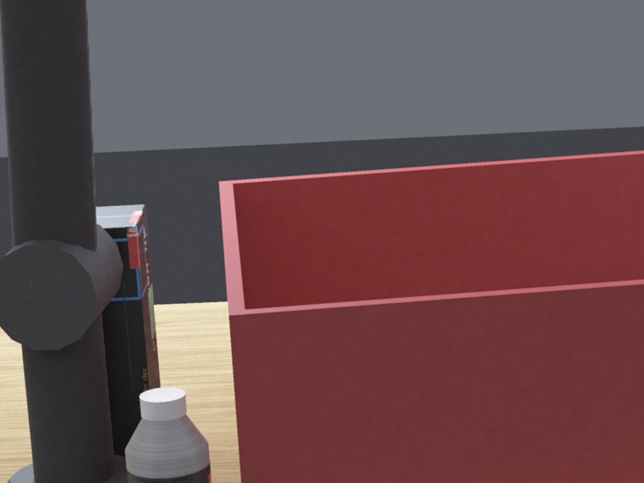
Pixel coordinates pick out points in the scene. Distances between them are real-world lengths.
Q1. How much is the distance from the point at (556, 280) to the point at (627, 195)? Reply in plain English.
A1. 0.3 ft

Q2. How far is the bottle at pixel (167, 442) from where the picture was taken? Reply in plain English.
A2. 4.9 ft.

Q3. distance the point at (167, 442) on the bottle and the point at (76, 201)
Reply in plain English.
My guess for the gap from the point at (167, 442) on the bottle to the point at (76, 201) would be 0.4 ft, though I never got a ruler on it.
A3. About 0.6 ft.

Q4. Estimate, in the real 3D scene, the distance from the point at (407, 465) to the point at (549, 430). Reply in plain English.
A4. The distance is about 0.3 ft.

